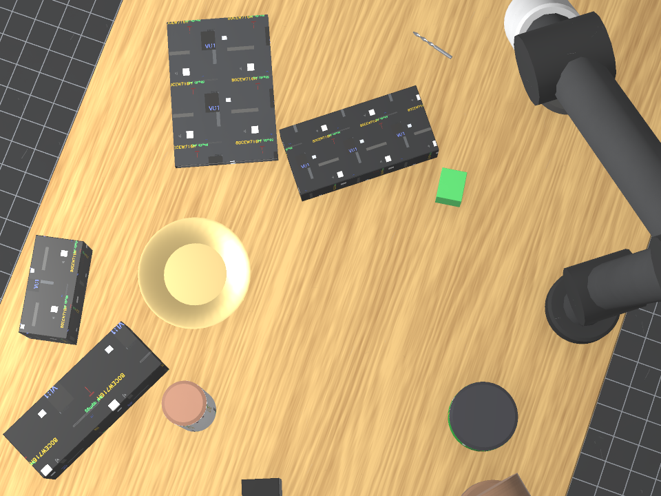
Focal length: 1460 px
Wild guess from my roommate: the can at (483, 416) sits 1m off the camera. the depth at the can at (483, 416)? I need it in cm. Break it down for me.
Actual span ≈ 8.4 cm
Edges: (458, 392), (507, 441)
Apparent span = √((507 − 458)² + (441 − 392)²) = 69 px
Depth = focal length × actual span ÷ apparent span = 1460 × 8.4 ÷ 69 = 177.7 cm
